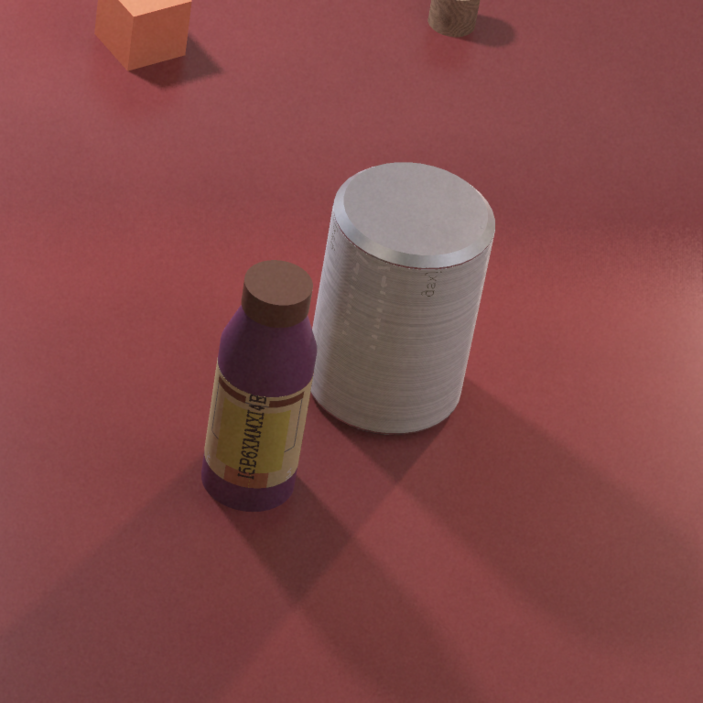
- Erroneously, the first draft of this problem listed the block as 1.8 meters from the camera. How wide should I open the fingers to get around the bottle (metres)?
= 0.04
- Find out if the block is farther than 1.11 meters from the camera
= Yes
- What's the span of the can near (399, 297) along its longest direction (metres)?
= 0.13
